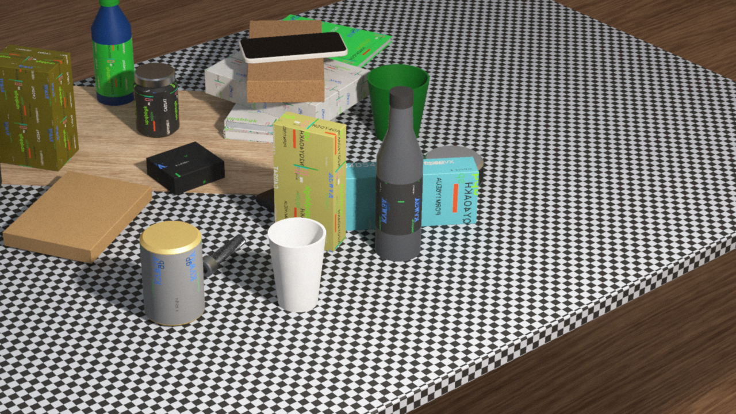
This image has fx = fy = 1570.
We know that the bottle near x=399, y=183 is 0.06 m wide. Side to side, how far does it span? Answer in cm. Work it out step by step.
True span = 6.0 cm, as given
No estimate is needed, so the answer is 6.0 cm.
